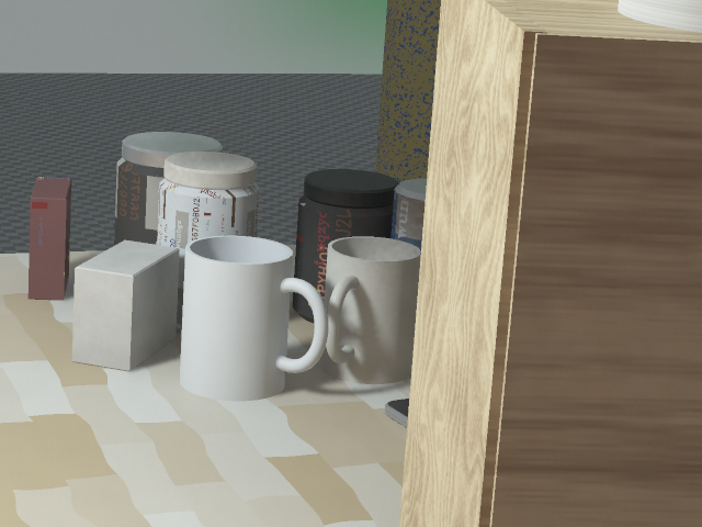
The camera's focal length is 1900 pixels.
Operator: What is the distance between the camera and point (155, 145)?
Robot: 60.7 in
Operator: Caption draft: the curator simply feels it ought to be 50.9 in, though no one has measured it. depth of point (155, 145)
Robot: 60.7 in
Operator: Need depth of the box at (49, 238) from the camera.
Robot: 60 in
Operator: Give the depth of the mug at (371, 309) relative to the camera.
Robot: 54.2 in
